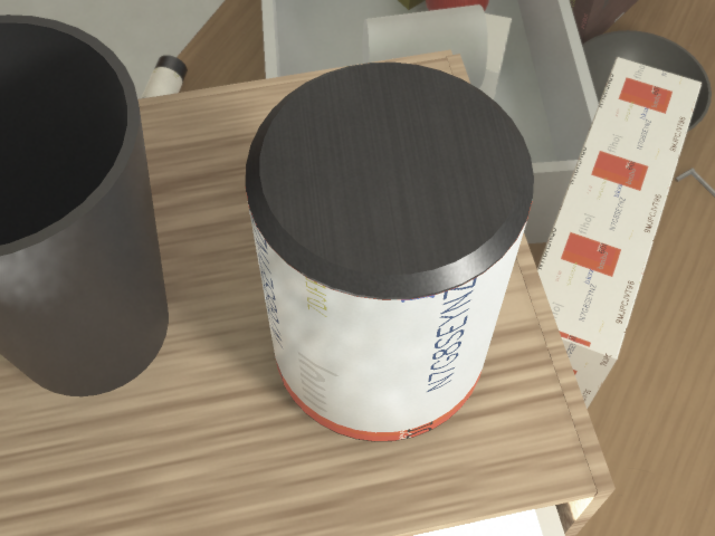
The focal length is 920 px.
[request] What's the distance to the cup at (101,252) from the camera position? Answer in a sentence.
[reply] It's roughly 24.1 cm from the lens.
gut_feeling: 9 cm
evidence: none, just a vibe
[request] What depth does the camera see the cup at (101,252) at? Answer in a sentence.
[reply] That's 24.1 cm.
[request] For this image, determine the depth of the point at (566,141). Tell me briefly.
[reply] 91 cm or so.
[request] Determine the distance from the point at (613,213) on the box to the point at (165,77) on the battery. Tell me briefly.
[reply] About 57.4 cm.
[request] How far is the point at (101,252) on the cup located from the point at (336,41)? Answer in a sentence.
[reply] I'd say 83 cm.
